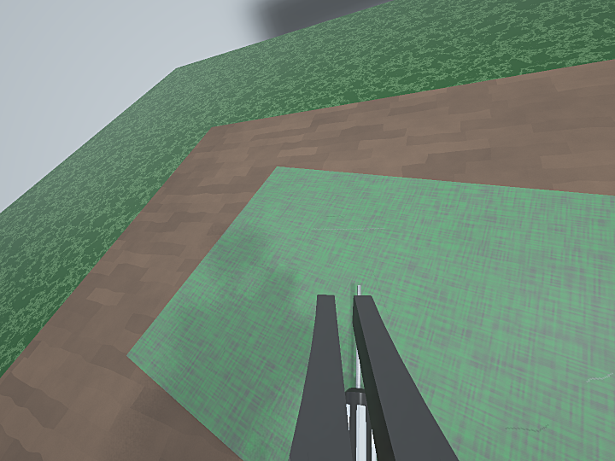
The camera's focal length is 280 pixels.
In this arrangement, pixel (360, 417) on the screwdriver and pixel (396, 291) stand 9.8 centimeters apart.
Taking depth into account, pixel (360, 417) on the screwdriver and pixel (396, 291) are 9.8 centimeters apart.
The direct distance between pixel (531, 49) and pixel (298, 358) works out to 254.9 centimeters.
